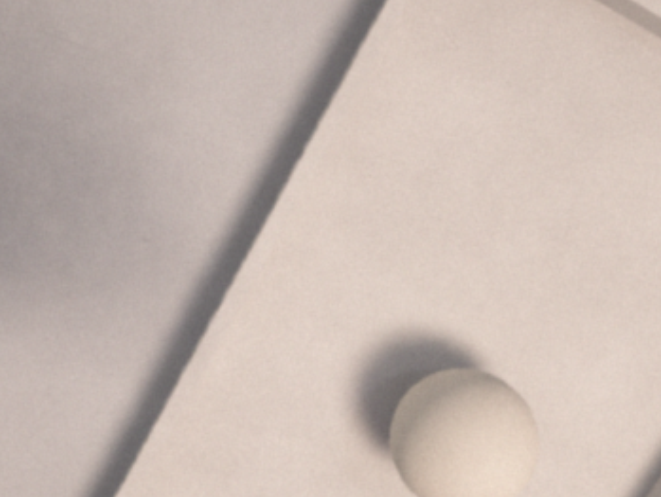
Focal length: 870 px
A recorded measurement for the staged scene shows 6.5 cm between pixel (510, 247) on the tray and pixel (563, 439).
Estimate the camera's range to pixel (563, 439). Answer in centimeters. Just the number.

28.6

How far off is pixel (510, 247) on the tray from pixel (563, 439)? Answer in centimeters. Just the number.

6.5

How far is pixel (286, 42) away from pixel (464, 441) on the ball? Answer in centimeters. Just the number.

12.8

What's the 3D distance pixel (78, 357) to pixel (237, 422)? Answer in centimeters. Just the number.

5.5

